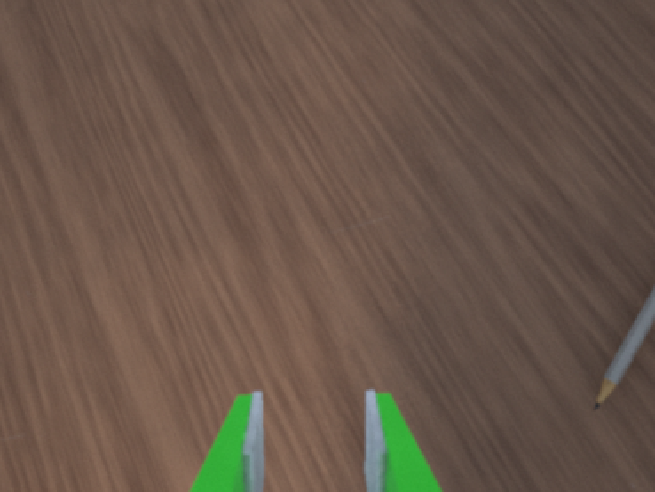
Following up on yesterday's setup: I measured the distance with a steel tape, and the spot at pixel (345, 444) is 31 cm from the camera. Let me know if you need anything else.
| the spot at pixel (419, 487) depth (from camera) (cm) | 6.9 |
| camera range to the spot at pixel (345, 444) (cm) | 31 |
